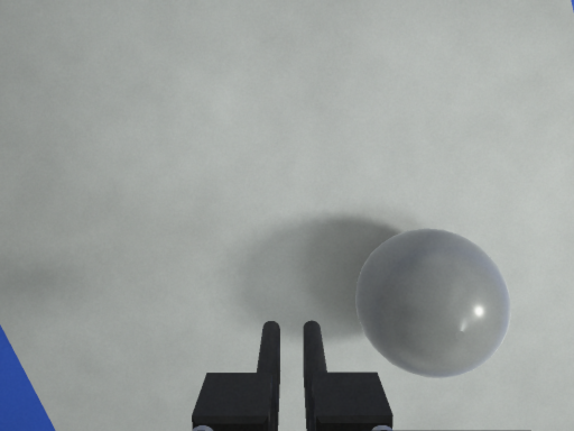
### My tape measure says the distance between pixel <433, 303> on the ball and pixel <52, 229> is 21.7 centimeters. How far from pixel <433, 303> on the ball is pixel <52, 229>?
21.7 centimeters

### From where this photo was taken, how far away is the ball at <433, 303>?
~17 centimeters

